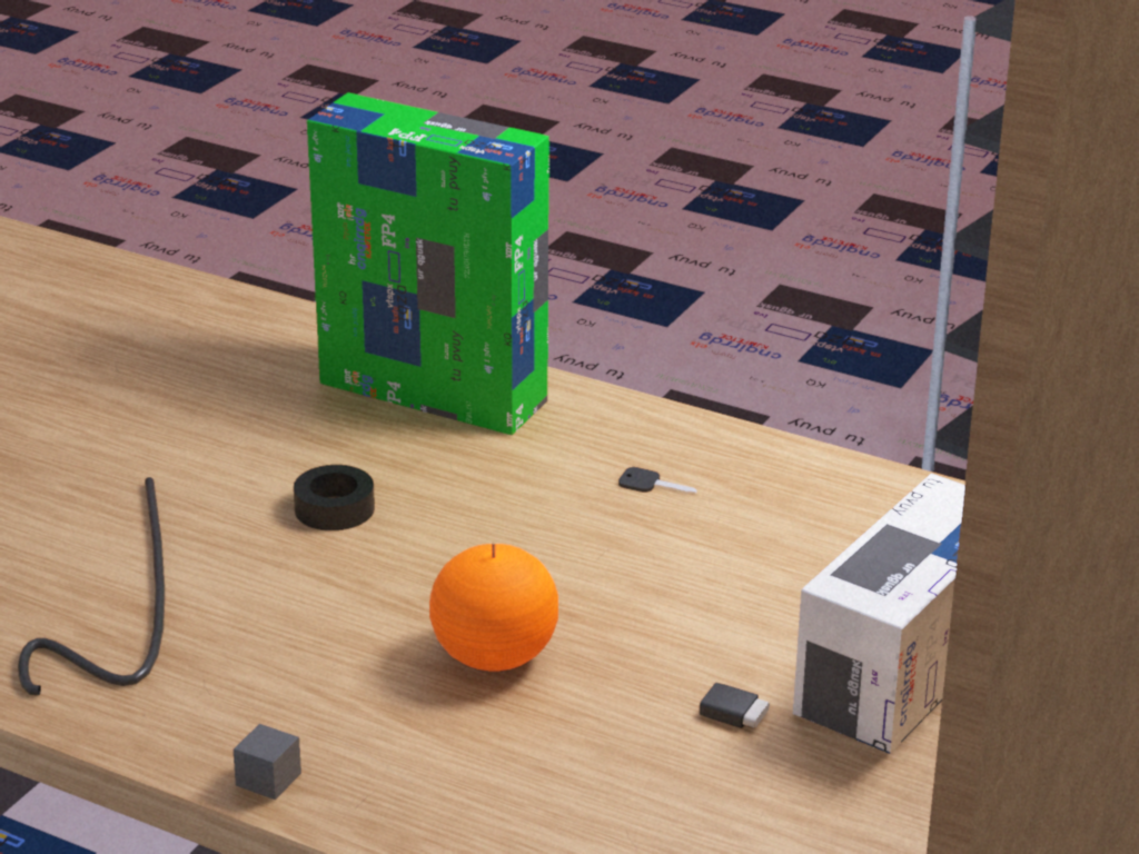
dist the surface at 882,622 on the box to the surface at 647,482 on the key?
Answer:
0.32 m
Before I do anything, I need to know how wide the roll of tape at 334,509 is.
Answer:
0.05 m
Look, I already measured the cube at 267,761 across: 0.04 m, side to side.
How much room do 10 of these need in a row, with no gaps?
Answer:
0.4 m
